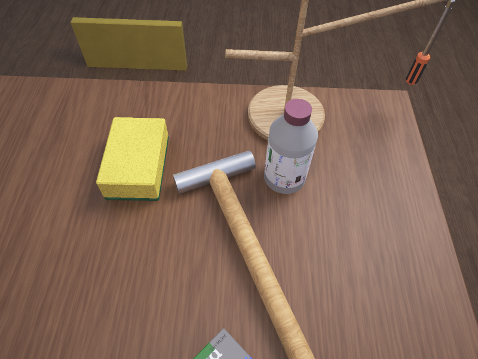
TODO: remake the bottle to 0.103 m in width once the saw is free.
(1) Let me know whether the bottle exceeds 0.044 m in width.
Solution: Yes.
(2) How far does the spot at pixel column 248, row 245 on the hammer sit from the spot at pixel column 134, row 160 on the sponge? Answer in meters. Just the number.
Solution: 0.185
